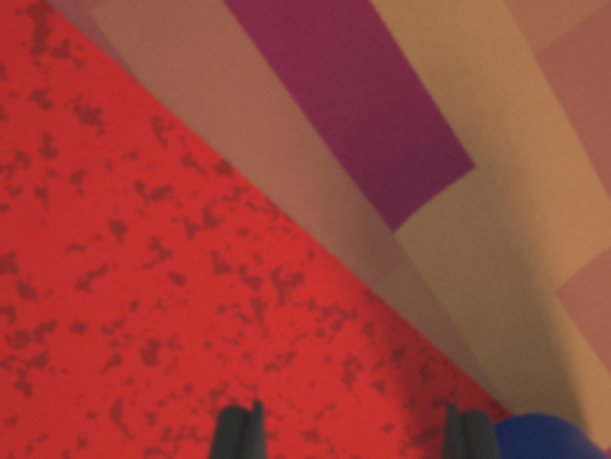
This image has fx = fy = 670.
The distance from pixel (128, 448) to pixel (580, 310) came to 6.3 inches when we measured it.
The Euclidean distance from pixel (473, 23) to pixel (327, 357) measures 4.6 inches.
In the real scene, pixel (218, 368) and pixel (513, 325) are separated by 4 inches, point to point.
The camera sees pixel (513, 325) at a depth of 8.9 inches.
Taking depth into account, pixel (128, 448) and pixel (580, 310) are 6.3 inches apart.
